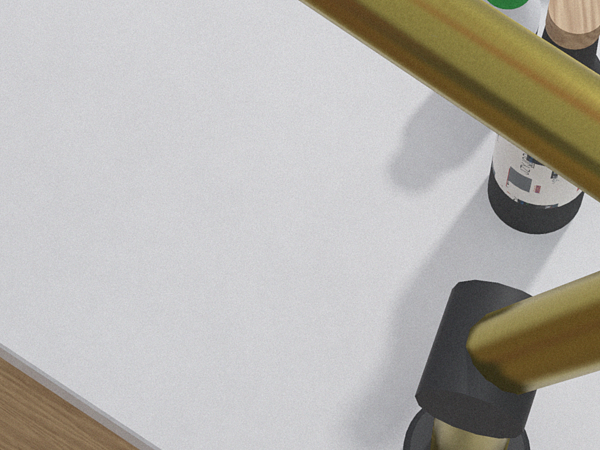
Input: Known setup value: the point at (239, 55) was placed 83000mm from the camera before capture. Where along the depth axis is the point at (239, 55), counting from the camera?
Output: About 1269mm, going by the photo. Is 83000mm a typo?
